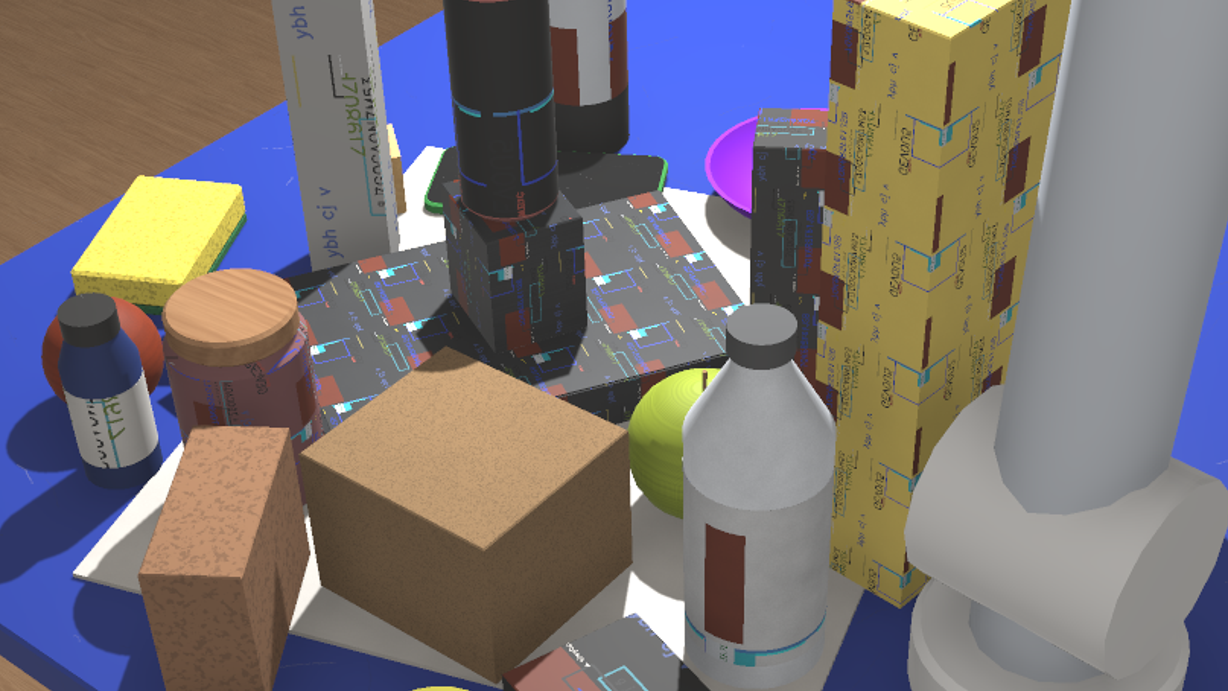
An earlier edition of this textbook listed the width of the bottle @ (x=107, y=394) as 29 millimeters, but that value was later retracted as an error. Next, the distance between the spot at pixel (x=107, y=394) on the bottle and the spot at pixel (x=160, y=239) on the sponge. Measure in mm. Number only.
207
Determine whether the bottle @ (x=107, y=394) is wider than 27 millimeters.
yep
